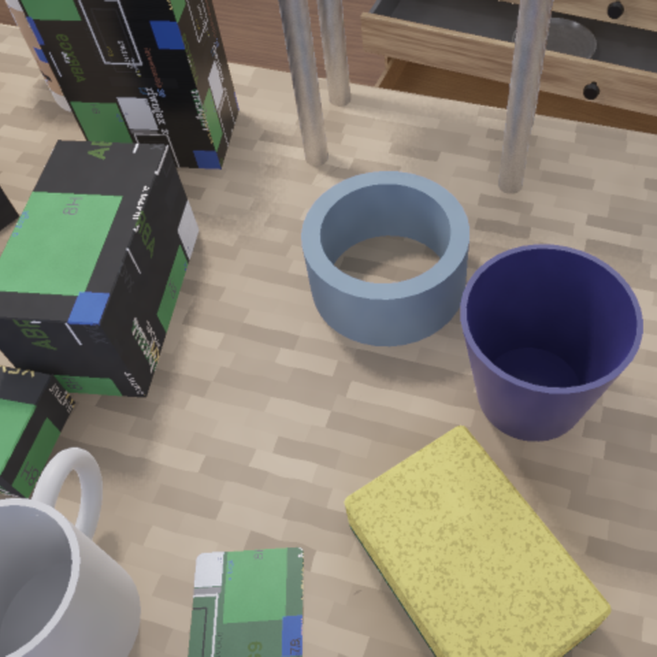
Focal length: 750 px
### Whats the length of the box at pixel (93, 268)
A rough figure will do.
14cm

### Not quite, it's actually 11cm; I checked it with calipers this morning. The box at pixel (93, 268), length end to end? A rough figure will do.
11cm

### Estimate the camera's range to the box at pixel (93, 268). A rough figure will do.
31cm

